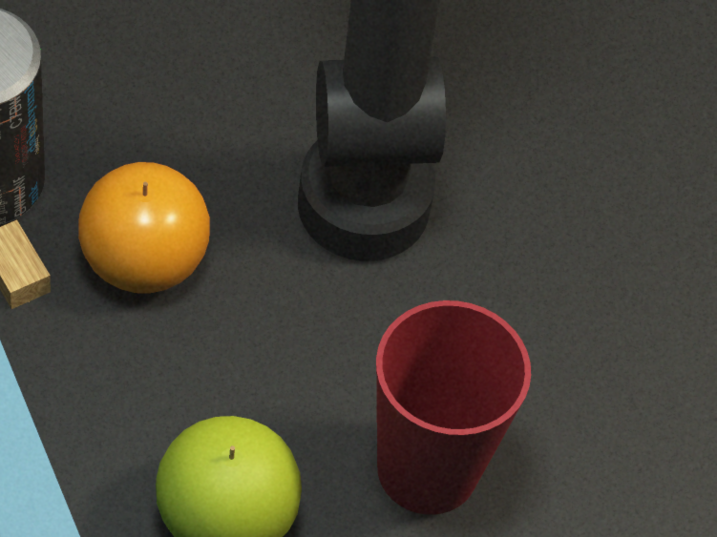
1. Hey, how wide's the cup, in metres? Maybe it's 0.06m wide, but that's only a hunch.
0.07m
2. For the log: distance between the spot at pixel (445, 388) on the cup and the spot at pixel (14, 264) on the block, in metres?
0.24m
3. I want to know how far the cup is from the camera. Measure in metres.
1.28m
